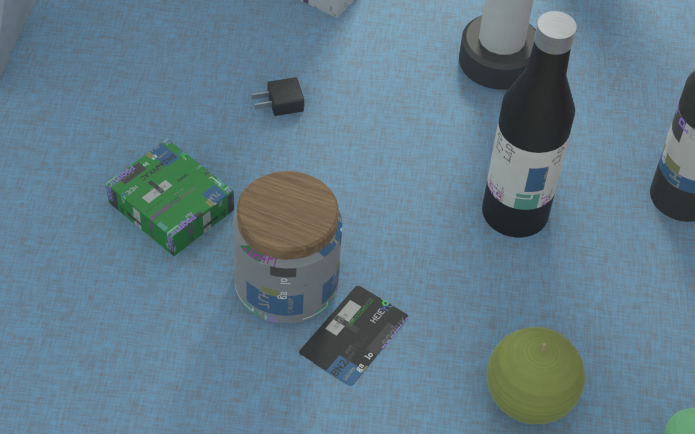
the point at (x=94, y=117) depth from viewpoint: 1315 mm
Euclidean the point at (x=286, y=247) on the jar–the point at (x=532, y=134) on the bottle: 219 mm
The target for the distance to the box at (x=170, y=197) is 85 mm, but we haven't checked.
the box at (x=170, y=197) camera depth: 1225 mm
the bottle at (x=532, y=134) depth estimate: 1143 mm
